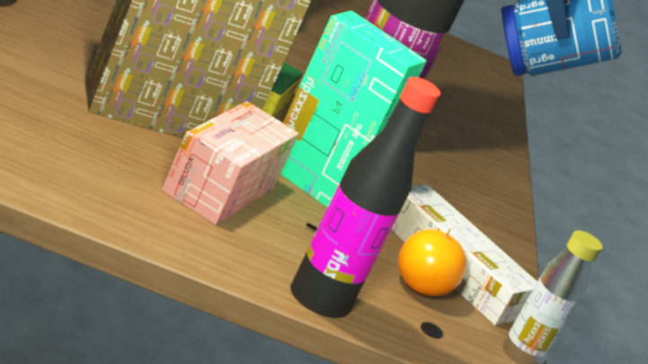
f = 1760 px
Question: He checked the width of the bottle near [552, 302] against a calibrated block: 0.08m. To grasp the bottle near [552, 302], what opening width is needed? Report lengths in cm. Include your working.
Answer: Physical size ≈ 8.0 cm, as given
So the width is 8.0 cm.
